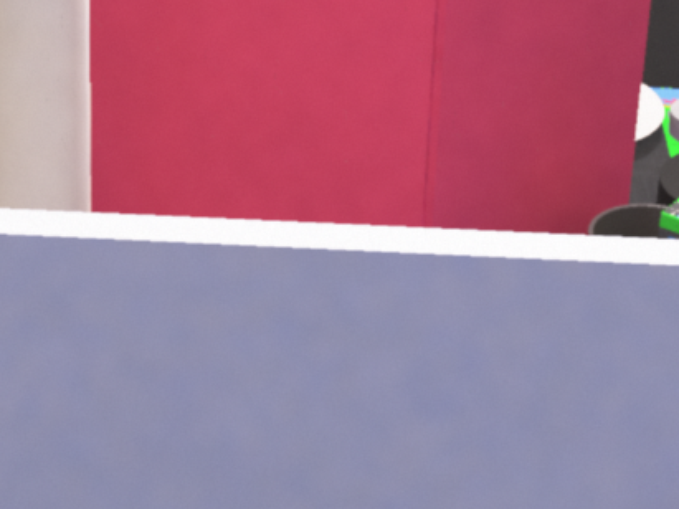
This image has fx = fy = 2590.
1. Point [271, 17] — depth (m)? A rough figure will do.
Approximately 1.7 m.
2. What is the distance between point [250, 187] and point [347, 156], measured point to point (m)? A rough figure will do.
About 0.1 m, straight-line.
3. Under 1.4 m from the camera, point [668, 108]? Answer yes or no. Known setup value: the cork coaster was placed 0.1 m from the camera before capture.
no
